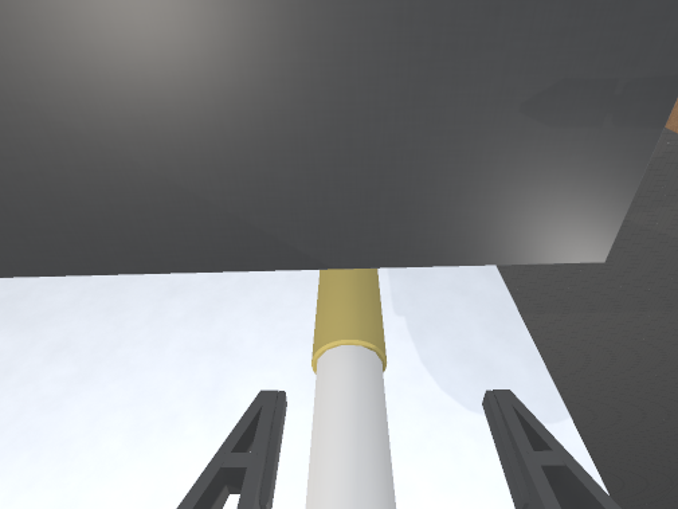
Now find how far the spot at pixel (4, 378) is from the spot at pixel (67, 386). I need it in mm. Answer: 101 millimeters.
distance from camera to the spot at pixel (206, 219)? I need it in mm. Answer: 371 millimeters.
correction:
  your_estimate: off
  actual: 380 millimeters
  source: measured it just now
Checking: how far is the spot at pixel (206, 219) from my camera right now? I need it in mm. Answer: 380 millimeters.
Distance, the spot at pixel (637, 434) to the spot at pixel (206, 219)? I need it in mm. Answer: 2888 millimeters.
